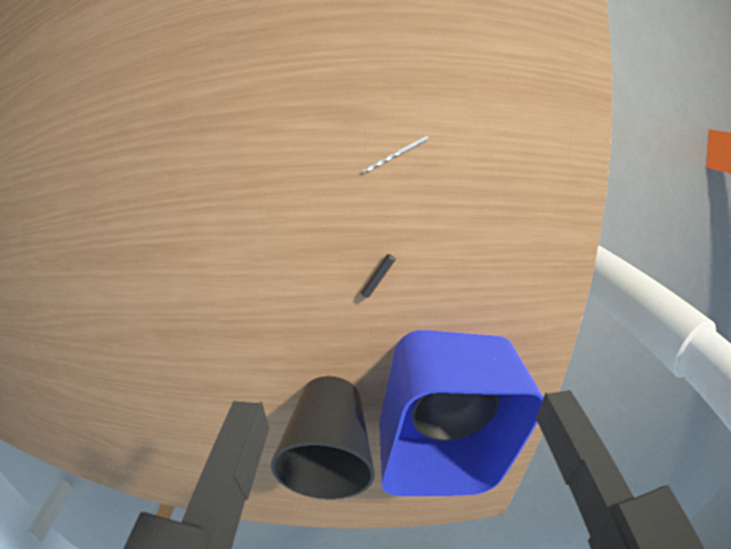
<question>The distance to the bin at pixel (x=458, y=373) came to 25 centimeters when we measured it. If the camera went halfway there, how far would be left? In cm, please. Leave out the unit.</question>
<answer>12.5</answer>
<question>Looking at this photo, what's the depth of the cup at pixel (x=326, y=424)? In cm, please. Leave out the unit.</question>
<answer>25.4</answer>
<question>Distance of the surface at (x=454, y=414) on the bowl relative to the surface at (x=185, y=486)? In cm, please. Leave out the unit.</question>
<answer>42.7</answer>
